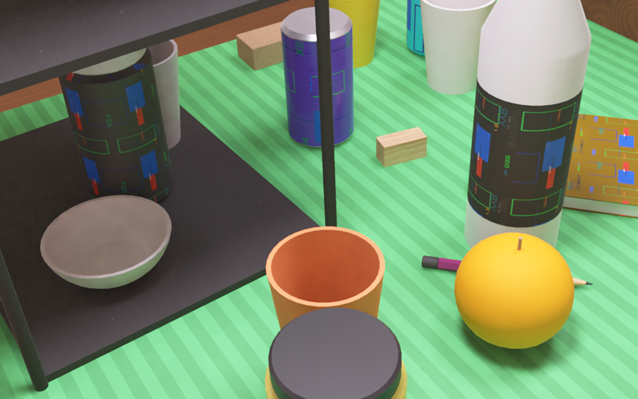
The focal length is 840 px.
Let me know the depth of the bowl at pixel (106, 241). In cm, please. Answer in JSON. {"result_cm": 70.3}
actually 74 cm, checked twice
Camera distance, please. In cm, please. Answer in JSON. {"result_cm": 74}
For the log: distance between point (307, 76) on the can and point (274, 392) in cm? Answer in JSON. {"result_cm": 40.7}
